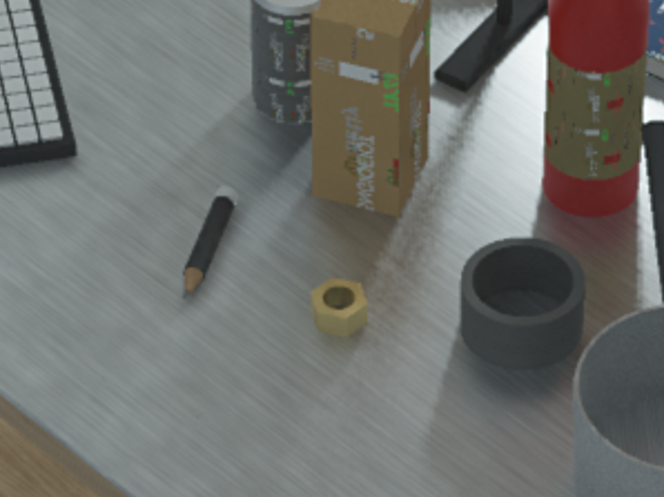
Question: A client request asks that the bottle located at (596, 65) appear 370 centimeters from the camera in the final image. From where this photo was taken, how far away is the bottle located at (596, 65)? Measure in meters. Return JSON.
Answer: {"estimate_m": 3.48}

